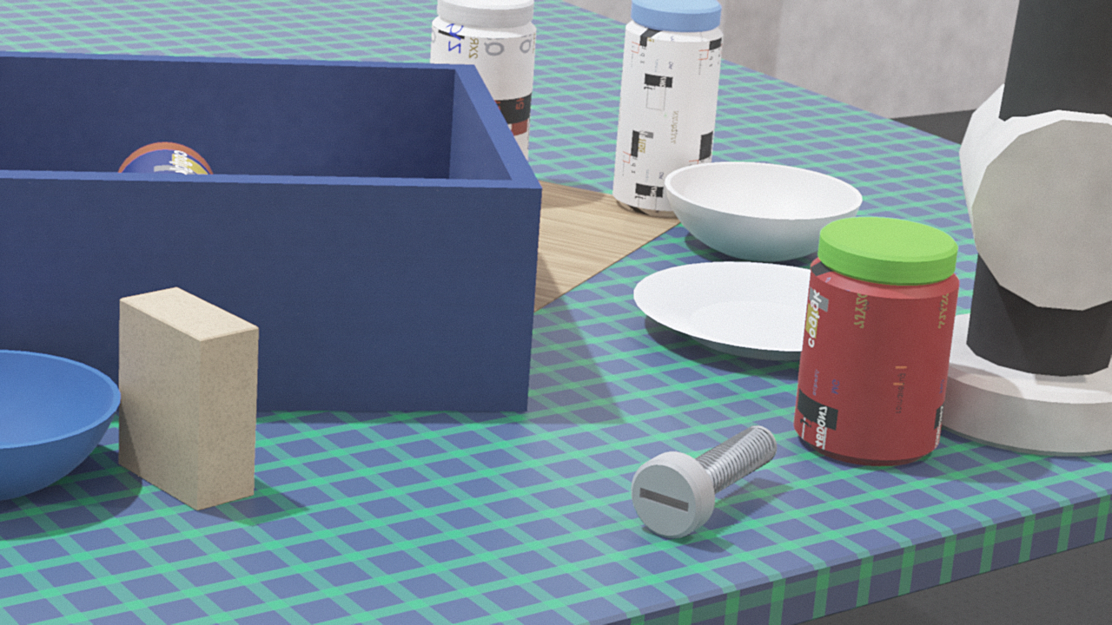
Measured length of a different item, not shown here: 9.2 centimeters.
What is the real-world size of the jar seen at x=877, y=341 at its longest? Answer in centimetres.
12.5 centimeters.
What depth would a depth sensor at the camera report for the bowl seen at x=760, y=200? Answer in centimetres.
157.5 centimeters.
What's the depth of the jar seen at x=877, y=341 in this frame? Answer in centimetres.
117.3 centimeters.
